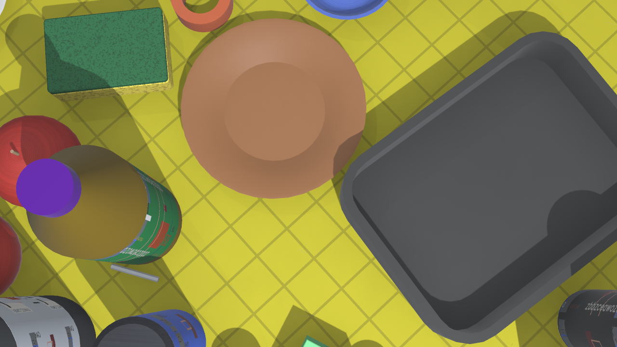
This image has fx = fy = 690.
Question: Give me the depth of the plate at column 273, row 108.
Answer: 0.578 meters.

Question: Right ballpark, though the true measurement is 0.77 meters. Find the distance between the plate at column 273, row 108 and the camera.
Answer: 0.77 meters.

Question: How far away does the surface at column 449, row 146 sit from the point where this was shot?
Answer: 0.765 meters.

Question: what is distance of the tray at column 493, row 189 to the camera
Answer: 0.757 meters.

